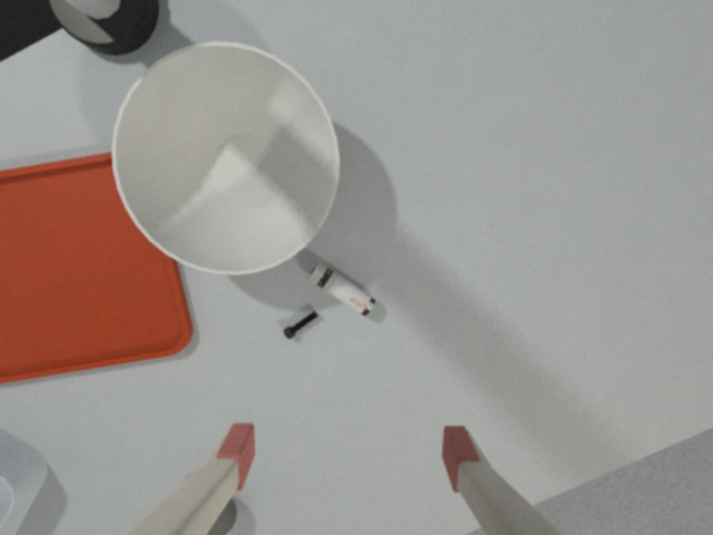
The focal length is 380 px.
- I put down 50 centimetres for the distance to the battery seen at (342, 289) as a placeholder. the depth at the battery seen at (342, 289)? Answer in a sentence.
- Measured from the camera, the battery seen at (342, 289) is 37.4 centimetres away.
